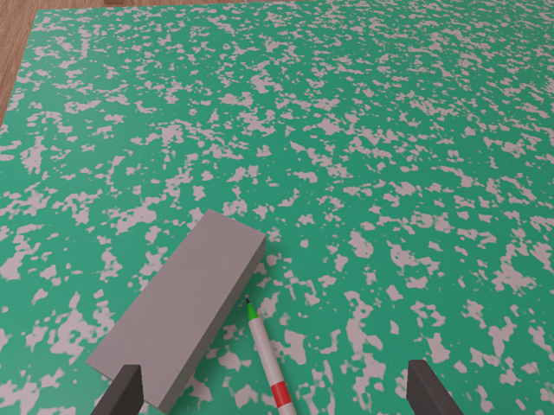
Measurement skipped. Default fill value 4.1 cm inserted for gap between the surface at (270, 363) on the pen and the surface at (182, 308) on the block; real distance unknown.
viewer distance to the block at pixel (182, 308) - 17.9 cm
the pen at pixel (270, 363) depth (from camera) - 18 cm
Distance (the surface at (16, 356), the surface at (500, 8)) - 71.6 cm
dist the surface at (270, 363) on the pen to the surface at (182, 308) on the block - 5.4 cm
